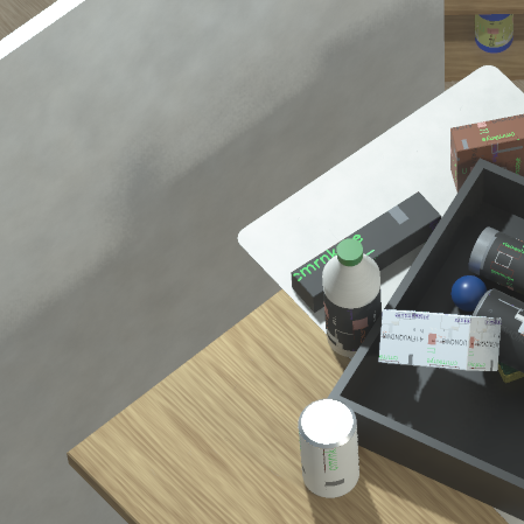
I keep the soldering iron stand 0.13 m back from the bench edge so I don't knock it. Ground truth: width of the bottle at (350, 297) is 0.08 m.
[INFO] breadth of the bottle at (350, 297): 0.08 m
